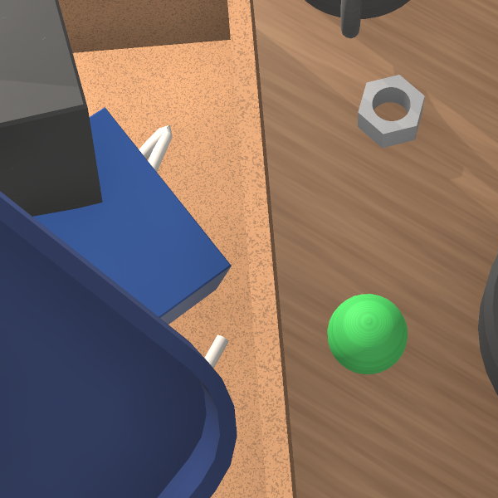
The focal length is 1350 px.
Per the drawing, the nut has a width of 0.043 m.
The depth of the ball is 0.84 m.
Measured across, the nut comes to 0.043 m.
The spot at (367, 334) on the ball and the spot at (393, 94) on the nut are 0.195 m apart.
